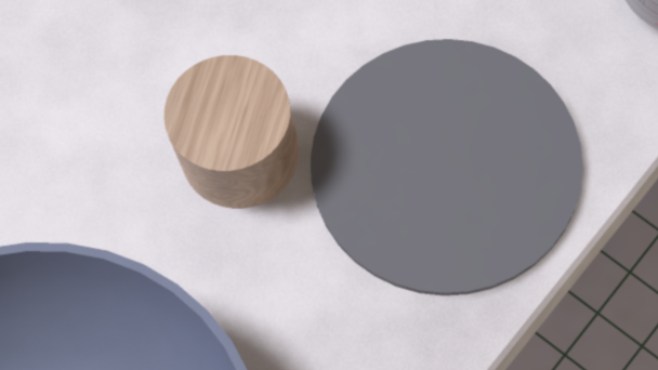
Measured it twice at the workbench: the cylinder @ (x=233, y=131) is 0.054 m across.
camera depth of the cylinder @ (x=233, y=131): 0.683 m.
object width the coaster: 0.128 m.
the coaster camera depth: 0.727 m.
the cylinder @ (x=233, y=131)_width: 0.054 m.
